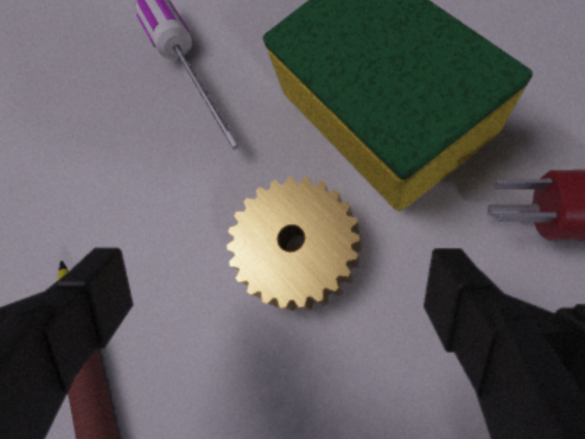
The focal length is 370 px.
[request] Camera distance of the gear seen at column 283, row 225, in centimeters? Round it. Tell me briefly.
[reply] The camera sees the gear seen at column 283, row 225 at a depth of 15 cm.
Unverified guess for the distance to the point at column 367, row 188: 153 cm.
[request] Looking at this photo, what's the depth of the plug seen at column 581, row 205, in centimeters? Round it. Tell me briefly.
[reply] The camera is separated from the plug seen at column 581, row 205 by 12 cm.
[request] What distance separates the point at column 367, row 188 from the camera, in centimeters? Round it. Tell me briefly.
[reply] The distance from the camera to the point at column 367, row 188 is 17 cm.
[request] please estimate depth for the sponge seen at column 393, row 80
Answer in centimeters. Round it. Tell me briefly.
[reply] Along the camera's viewing axis, the sponge seen at column 393, row 80 is 14 cm out.
